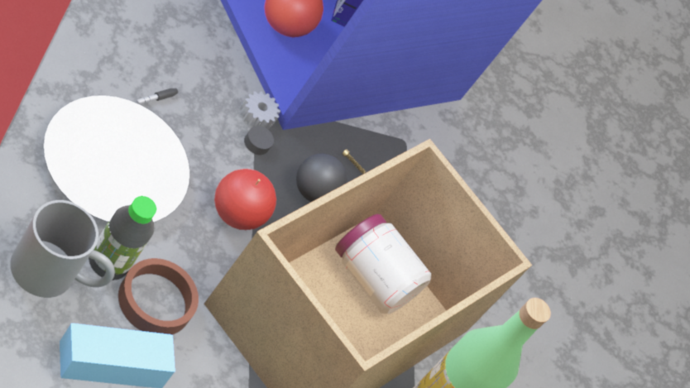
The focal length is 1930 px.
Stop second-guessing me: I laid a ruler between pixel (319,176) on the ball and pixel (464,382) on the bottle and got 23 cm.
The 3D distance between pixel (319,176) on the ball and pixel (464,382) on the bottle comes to 23 cm.
